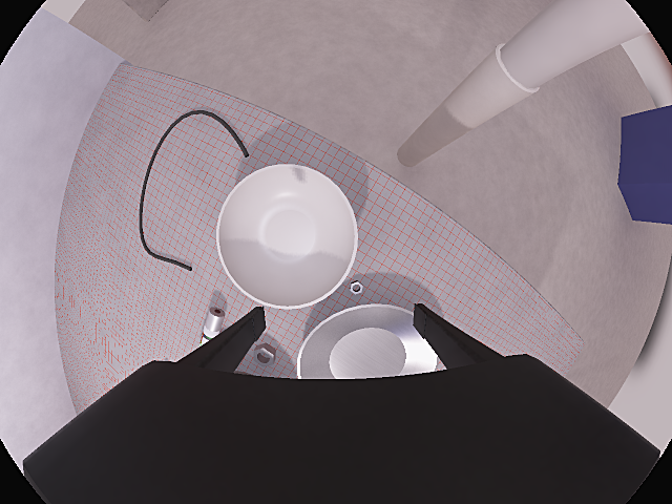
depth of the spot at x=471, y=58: 29.1 inches
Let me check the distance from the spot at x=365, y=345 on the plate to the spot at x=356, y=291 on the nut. 2.8 inches
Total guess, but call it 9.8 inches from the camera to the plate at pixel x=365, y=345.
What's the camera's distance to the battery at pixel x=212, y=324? 9.8 inches
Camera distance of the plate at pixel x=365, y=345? 10.6 inches
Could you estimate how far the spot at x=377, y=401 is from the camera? 1.6 inches
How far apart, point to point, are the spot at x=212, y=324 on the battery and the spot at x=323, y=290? 5.7 inches
